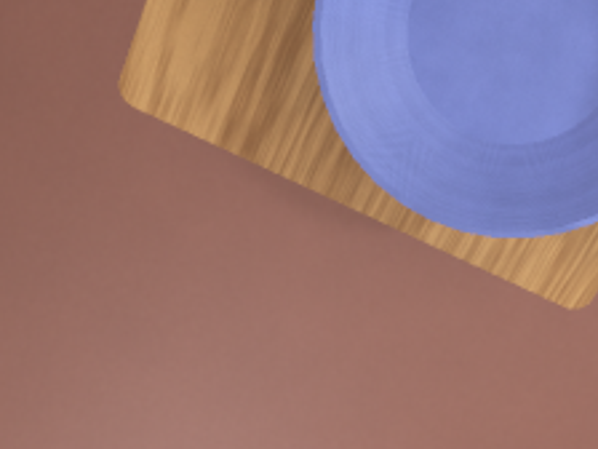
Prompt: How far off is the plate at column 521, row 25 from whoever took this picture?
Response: 0.35 metres, roughly.

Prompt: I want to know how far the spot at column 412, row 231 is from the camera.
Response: The camera is 0.39 metres from the spot at column 412, row 231.

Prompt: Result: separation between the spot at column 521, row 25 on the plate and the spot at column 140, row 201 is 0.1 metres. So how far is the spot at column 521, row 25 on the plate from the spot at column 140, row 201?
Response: It comes to 0.1 metres.

